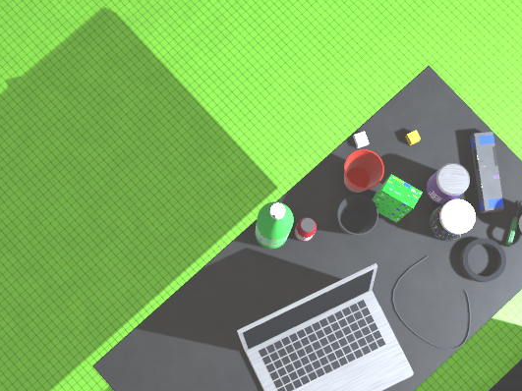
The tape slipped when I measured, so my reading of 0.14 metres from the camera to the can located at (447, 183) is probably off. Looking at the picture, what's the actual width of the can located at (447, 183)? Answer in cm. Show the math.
Depth ≈ 197.0 cm
Endpoints: (436, 171), (459, 194)
Span in the image = √((459 - 436)² + (194 - 171)²) = 33 px
Focal length ≈ 900 px
Actual span = depth × span in the image / focal length = 197.0 × 33 / 900 = 7.2 cm
